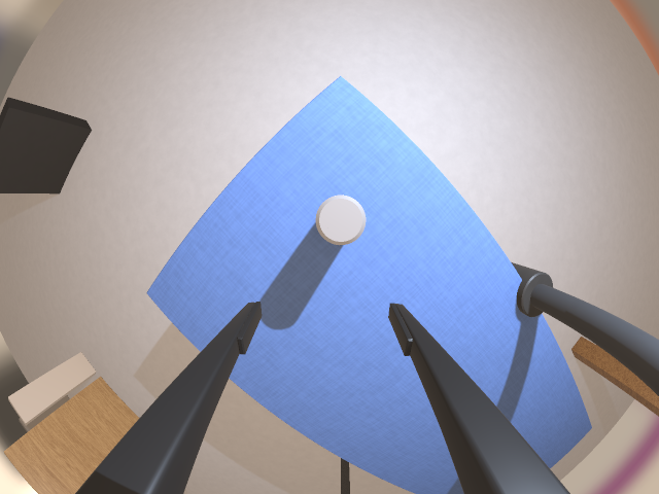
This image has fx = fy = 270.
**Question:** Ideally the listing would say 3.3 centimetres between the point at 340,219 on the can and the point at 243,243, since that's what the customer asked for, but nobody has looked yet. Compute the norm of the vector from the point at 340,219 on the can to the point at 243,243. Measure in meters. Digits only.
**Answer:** 0.208

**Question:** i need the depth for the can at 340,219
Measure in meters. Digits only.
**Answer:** 0.276

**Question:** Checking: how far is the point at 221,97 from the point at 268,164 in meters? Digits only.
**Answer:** 1.144

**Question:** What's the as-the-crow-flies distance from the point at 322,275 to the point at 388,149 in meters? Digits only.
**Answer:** 0.224

